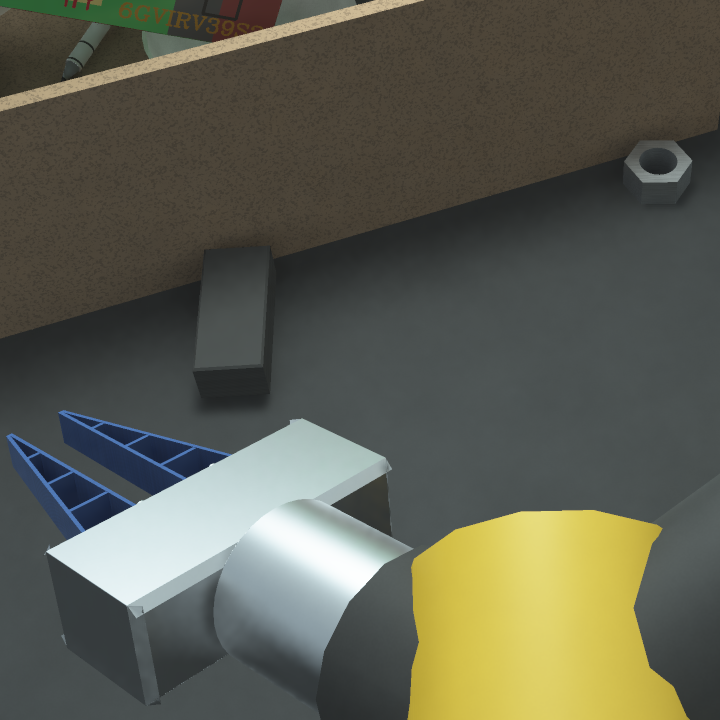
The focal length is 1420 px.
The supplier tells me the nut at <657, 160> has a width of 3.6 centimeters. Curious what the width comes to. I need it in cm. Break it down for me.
Physical size = 3.6 cm (as stated)
Answer: 3.6 cm
